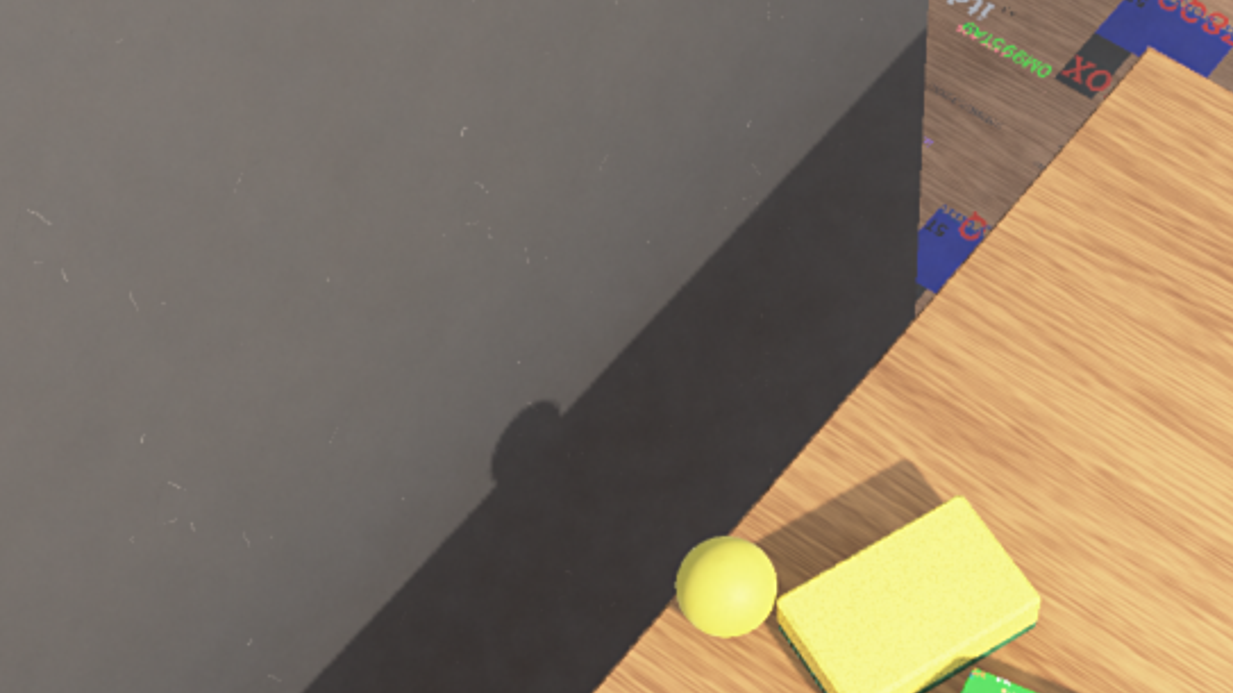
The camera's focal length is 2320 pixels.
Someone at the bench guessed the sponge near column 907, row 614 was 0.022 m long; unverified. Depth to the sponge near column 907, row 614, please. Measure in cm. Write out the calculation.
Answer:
Actual size ≈ 9.8 cm
Opposite edges: (809, 671), (1004, 553)
Apparent size = √((1004 − 809)² + (671 − 553)²) = 228 px
Depth = focal length × actual size ÷ apparent size = 2320 × 9.8 ÷ 228 = 99.7 cm
